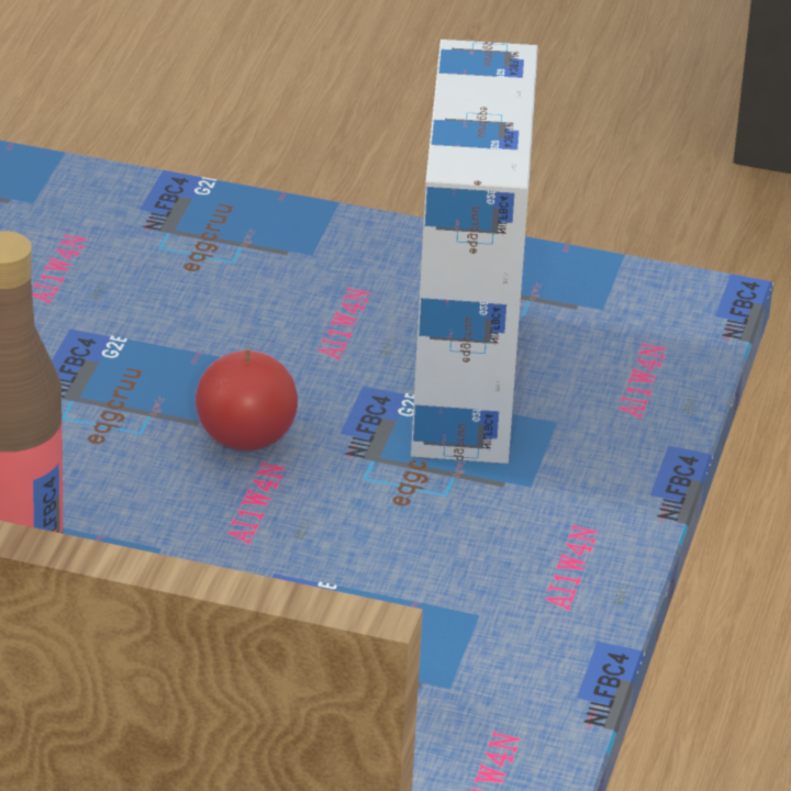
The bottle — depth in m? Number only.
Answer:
2.12
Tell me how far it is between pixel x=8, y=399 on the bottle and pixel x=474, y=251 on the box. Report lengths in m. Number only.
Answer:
0.3
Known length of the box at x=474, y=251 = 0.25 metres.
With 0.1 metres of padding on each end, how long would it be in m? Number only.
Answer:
0.45
